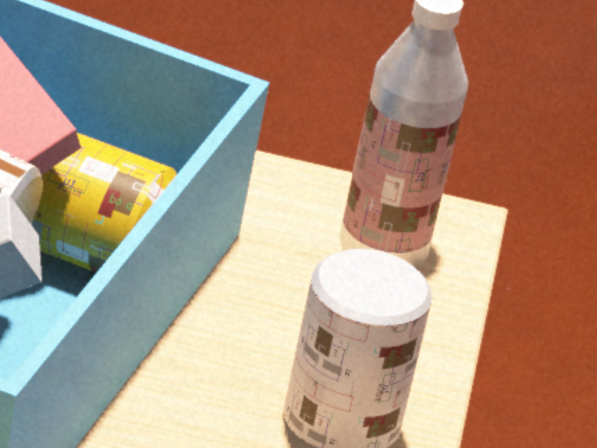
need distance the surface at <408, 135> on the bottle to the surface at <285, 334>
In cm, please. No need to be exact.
15 cm.
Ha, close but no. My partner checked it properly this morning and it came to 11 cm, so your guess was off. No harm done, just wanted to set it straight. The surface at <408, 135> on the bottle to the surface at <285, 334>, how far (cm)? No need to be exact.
11 cm.
